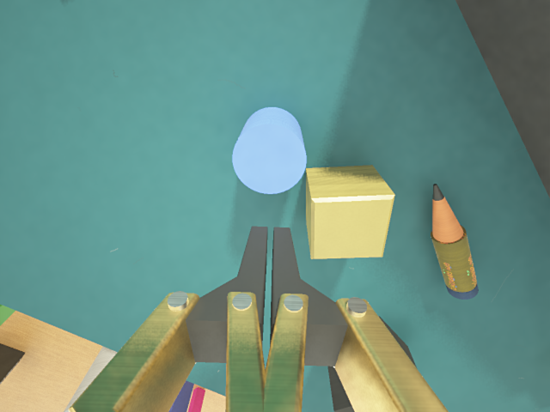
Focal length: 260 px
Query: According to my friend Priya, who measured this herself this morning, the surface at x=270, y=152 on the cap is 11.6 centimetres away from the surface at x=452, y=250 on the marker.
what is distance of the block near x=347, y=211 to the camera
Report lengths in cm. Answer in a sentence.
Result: The range from the camera to the block near x=347, y=211 is 11 centimetres.
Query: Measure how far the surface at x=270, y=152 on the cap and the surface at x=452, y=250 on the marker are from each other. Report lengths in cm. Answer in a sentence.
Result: Measured point to point, the surface at x=270, y=152 on the cap and the surface at x=452, y=250 on the marker are 11.6 centimetres apart.
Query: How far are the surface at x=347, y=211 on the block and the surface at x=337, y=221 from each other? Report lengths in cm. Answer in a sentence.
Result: Measured point to point, the surface at x=347, y=211 on the block and the surface at x=337, y=221 are 0.7 centimetres apart.
